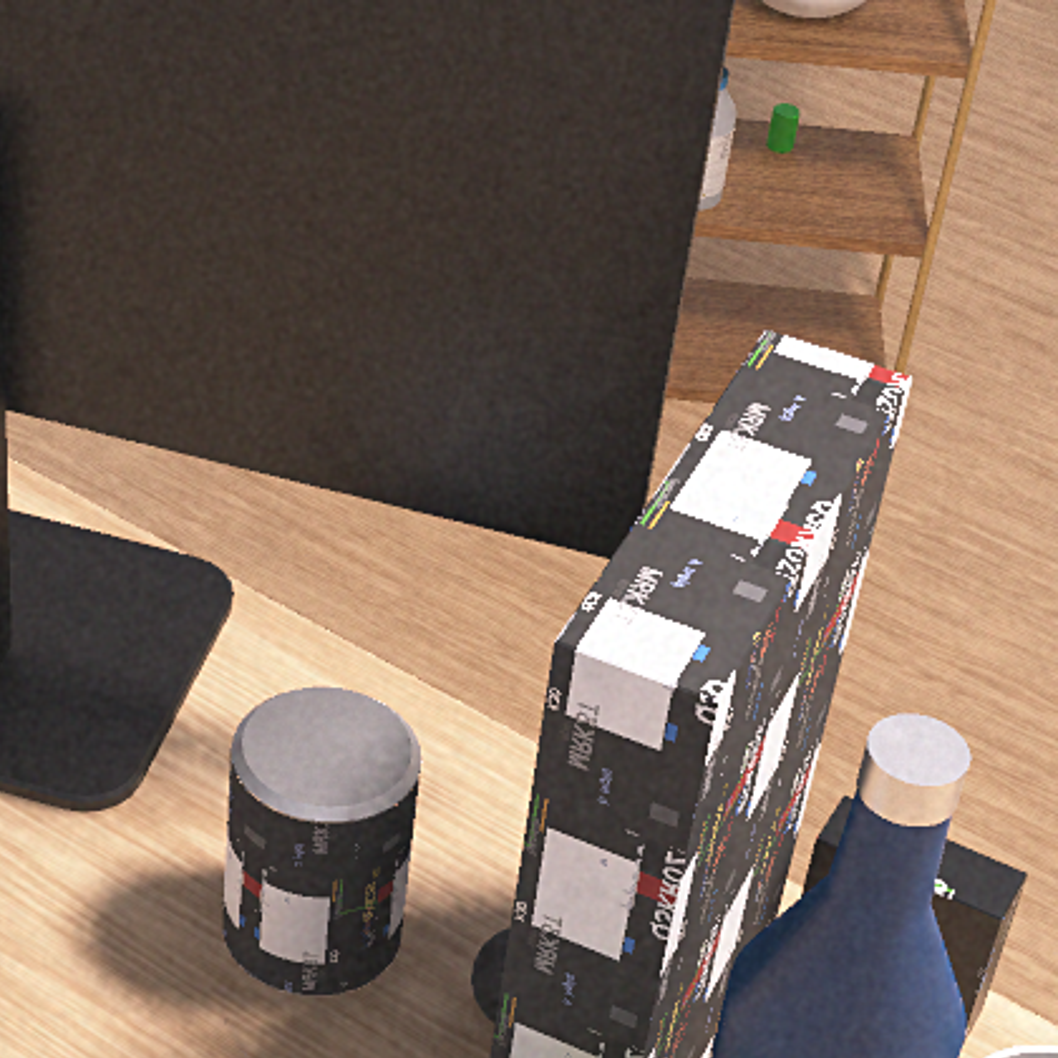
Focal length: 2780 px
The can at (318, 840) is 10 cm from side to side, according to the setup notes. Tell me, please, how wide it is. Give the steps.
True size = 10.0 cm (your figure)
No estimate is needed, so the answer is 10.0 cm.
